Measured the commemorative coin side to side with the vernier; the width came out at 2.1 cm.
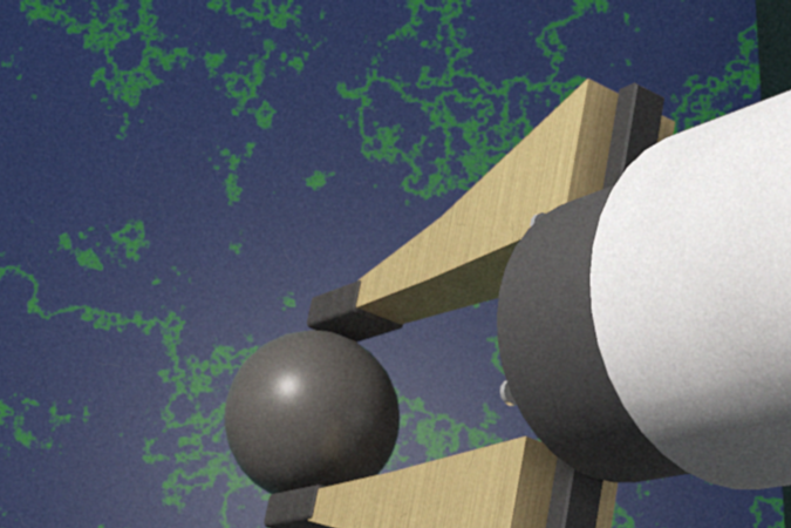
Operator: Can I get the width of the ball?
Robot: Around 4.1 cm across.
